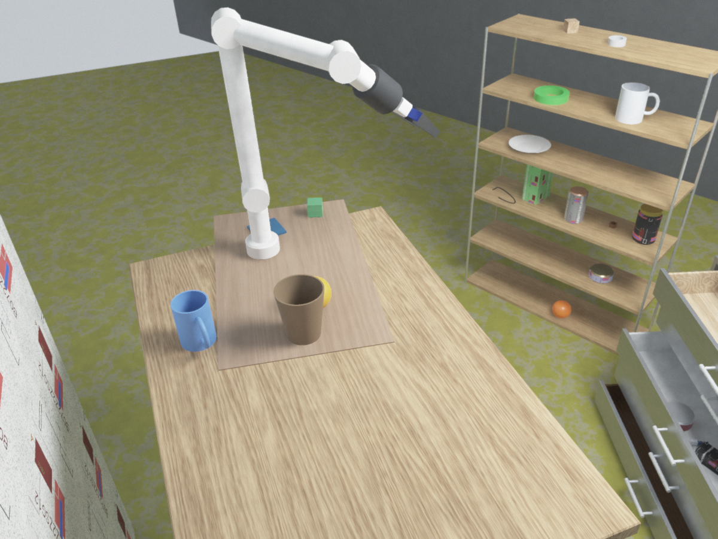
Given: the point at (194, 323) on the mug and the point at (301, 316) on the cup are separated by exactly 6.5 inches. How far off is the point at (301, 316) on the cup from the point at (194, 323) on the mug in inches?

6.5 inches.

